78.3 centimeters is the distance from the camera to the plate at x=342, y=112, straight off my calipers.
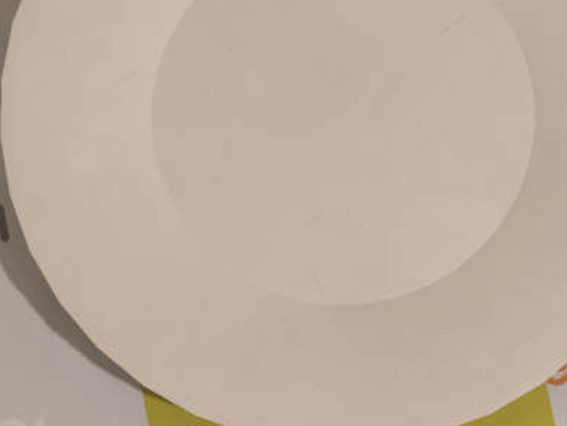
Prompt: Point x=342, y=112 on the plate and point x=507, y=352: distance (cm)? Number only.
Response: 7.2

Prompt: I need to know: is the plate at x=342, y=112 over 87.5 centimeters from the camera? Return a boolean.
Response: false

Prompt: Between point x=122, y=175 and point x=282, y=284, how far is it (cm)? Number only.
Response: 4.7

